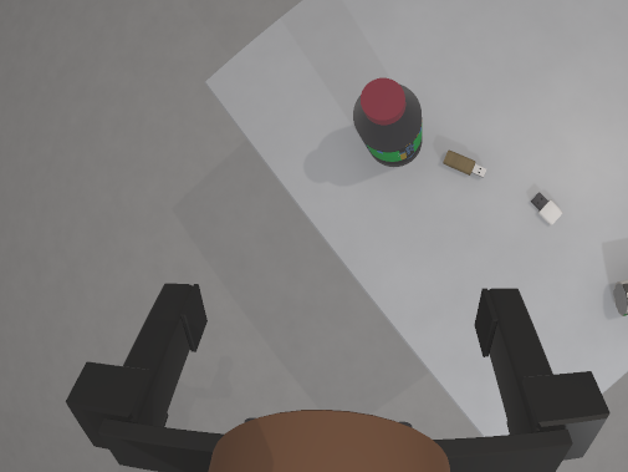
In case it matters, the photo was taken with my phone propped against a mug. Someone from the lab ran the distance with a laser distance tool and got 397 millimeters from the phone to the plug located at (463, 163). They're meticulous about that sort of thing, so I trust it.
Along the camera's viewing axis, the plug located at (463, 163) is 397 millimeters out.
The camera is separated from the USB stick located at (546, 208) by 382 millimeters.
